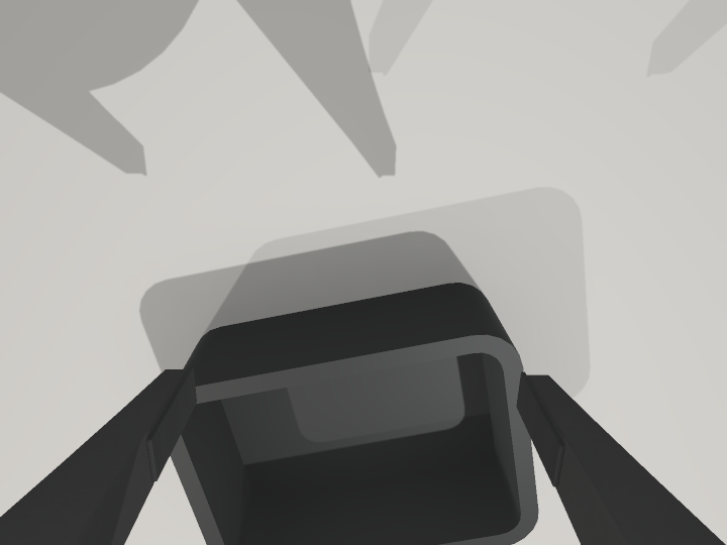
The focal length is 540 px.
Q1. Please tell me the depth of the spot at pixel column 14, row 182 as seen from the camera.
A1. 16.5 centimeters

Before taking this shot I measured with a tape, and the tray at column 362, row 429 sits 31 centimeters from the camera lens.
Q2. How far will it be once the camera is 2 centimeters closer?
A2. 29 centimeters

